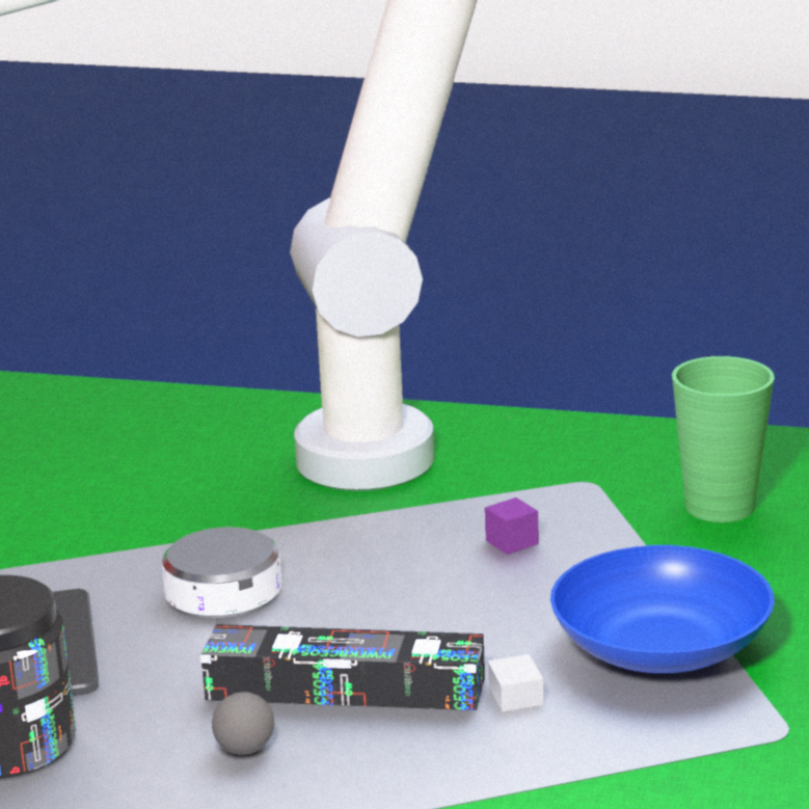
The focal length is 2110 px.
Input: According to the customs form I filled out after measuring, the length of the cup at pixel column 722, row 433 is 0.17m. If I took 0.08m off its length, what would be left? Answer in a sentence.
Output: That would be 0.09m.
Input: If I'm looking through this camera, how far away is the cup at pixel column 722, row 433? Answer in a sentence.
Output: The camera is separated from the cup at pixel column 722, row 433 by 2.1m.
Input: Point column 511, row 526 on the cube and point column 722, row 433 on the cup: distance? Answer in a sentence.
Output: Between point column 511, row 526 on the cube and point column 722, row 433 on the cup, the distance is 0.23m.
